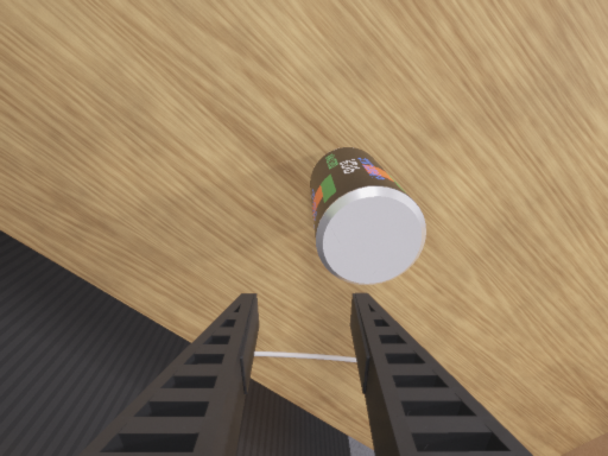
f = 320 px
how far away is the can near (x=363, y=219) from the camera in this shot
18 centimeters.
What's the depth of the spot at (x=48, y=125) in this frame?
27.3 centimeters.
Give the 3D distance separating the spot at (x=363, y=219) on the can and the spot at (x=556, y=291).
31.1 centimeters.
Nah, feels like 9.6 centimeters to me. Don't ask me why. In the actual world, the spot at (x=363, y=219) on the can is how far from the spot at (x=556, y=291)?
31.1 centimeters.
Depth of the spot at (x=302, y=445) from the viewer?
70.7 centimeters.
